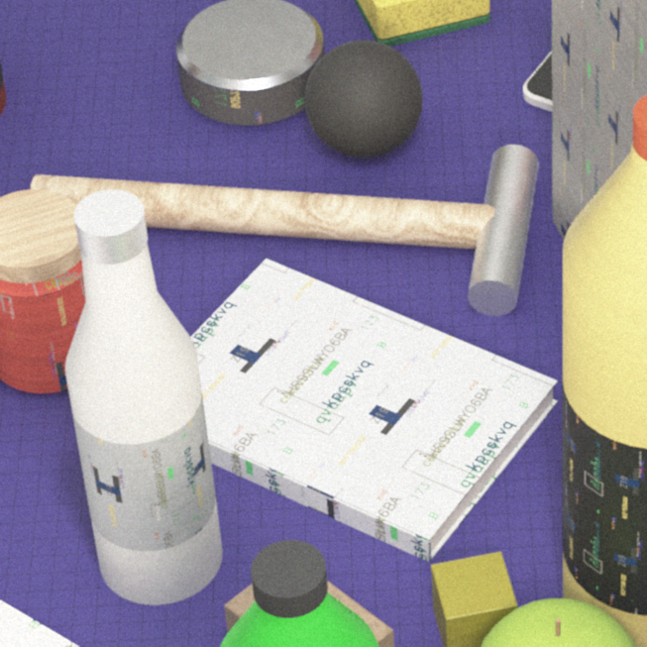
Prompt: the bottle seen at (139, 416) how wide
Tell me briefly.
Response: For the bottle seen at (139, 416), the width is 0.06 meters.

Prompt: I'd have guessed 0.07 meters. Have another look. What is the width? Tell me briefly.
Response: The width across the bottle seen at (139, 416) works out to 0.06 meters.

